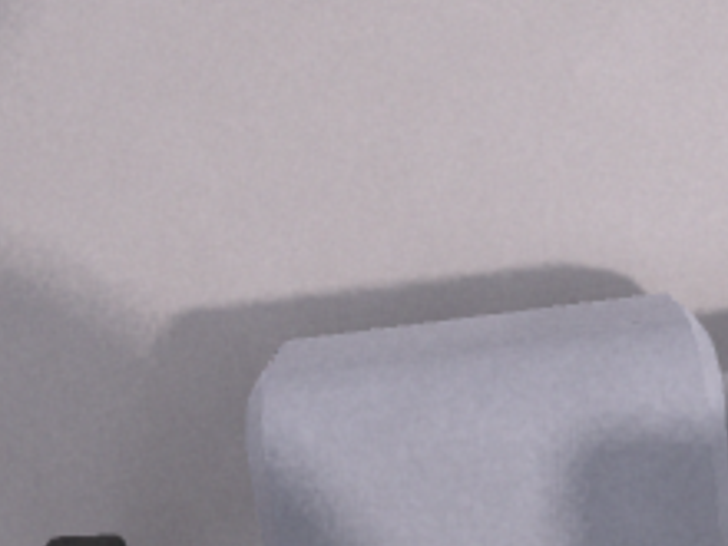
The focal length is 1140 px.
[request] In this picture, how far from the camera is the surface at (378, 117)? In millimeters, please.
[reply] Approximately 113mm.
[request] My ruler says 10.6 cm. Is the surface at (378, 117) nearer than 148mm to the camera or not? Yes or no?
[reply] Yes.
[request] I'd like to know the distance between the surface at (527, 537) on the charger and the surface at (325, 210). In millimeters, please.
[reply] Approximately 36mm.
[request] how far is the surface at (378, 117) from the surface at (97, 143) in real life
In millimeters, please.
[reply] Approximately 25mm.
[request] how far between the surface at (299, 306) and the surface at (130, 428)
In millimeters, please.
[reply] Approximately 20mm.
